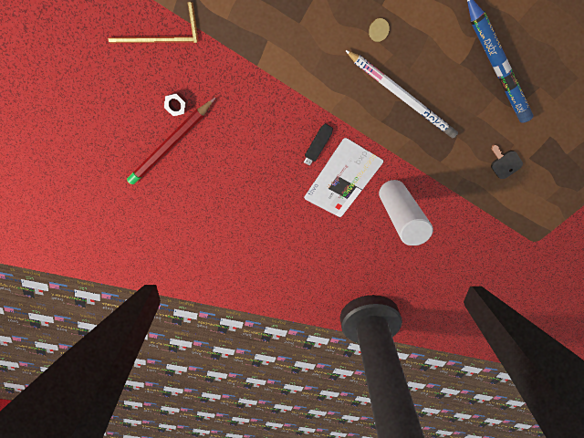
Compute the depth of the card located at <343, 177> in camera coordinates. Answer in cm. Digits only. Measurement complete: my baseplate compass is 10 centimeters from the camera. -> 36.2
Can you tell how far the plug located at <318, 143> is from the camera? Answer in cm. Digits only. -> 33.6
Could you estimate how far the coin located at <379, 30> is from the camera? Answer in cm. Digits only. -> 28.4
